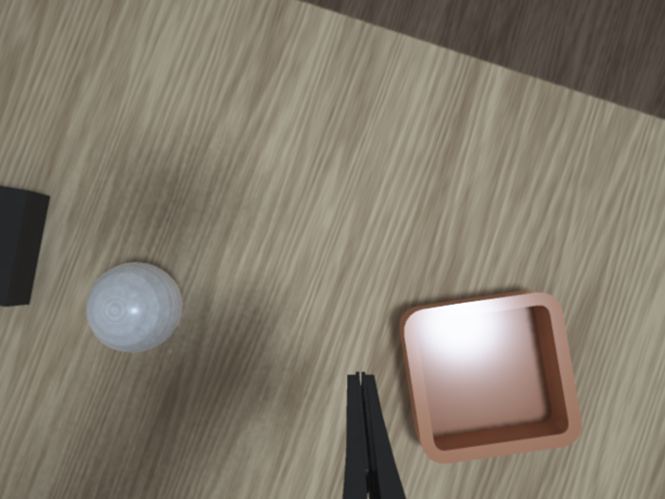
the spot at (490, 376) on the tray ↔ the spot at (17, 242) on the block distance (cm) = 31.7
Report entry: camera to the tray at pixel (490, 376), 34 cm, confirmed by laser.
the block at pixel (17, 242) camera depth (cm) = 33.3
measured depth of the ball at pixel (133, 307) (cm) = 29.7
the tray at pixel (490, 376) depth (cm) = 34
